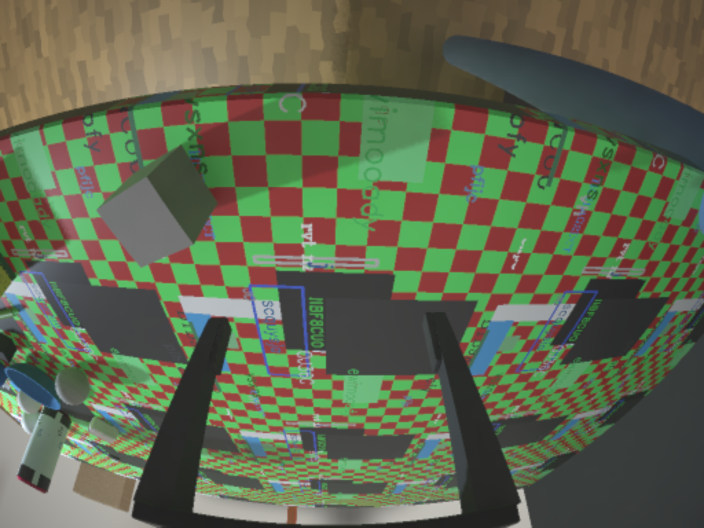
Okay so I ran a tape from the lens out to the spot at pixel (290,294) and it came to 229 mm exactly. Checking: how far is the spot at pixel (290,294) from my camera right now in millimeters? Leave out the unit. 229
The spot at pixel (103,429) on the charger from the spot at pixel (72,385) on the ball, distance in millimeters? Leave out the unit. 179
